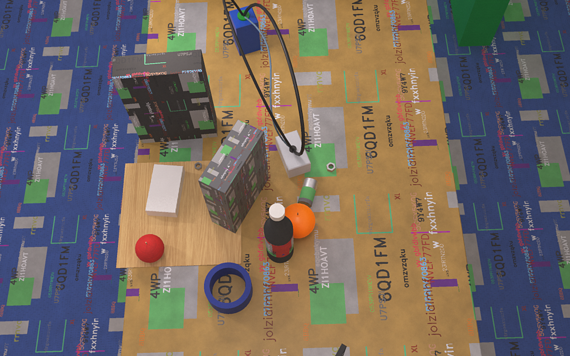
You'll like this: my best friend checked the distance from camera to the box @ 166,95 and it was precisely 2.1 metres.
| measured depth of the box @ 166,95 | 2.1 metres |
